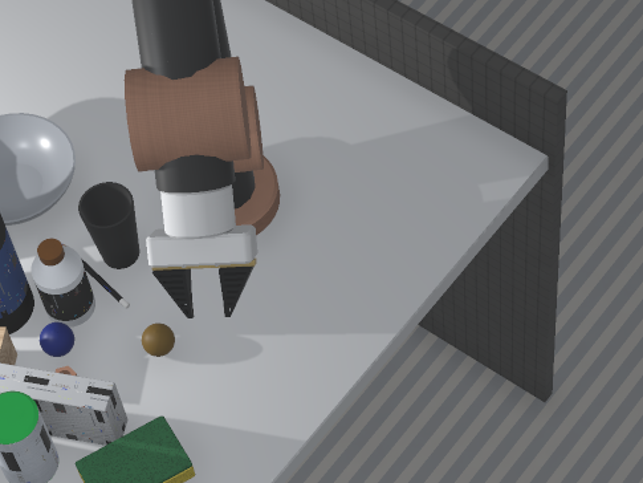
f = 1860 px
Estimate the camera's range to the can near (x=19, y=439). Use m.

2.03

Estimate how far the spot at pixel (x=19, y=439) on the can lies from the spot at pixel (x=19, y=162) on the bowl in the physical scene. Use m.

0.48

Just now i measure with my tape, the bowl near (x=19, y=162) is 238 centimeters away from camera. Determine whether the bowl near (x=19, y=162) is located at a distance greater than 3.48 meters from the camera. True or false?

False

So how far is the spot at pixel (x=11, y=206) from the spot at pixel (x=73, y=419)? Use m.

0.36

